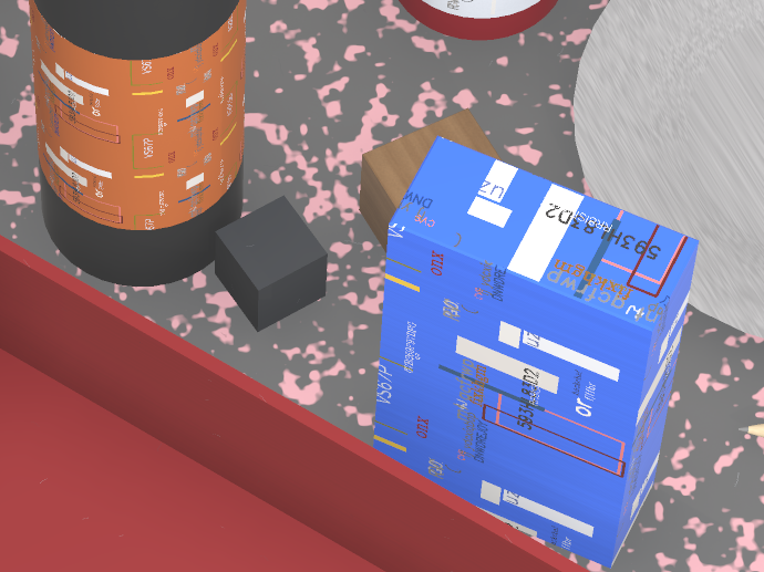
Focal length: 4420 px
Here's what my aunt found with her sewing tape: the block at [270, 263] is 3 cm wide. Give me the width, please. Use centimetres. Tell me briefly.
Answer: 3 cm wide.
